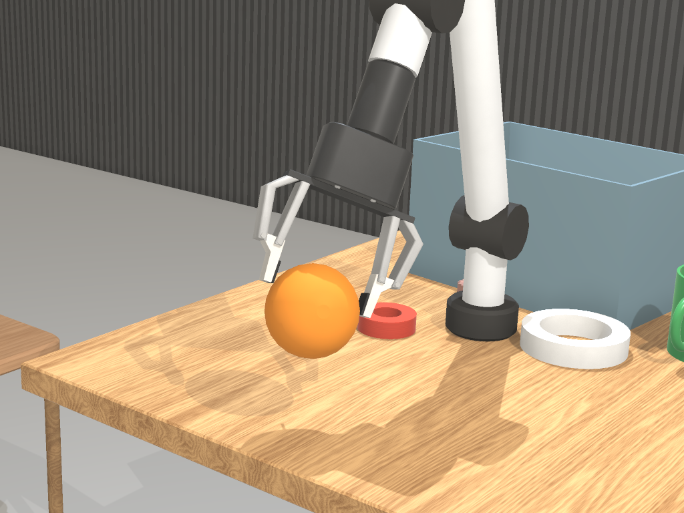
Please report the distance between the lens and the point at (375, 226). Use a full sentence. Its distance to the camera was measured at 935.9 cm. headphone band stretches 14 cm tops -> The point at (375, 226) is at a depth of 935.9 cm.
